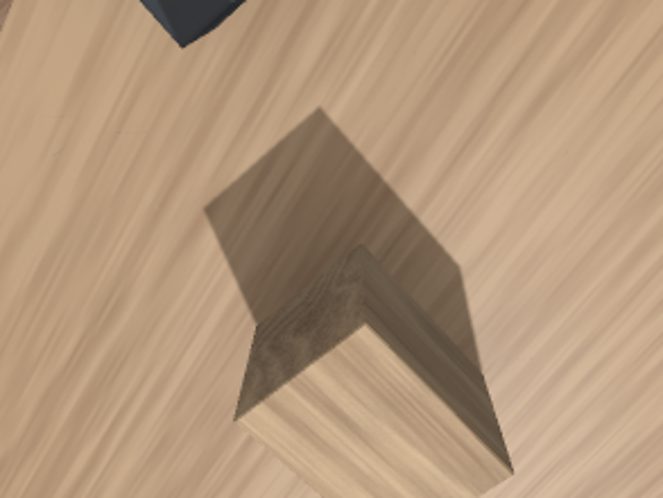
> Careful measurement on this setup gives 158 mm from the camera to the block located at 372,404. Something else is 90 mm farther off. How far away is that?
248 mm
